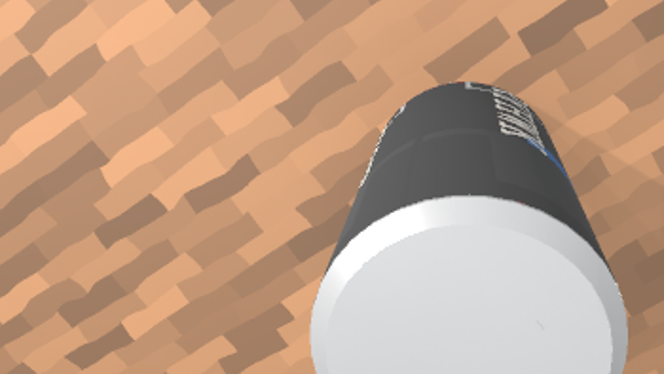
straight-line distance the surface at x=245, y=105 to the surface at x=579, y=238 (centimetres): 15.6
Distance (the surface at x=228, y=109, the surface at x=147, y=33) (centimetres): 3.8
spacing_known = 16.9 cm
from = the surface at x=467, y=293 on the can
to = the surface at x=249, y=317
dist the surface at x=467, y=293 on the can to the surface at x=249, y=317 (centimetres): 16.9
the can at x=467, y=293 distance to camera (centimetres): 13.4
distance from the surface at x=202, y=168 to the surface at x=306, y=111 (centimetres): 4.6
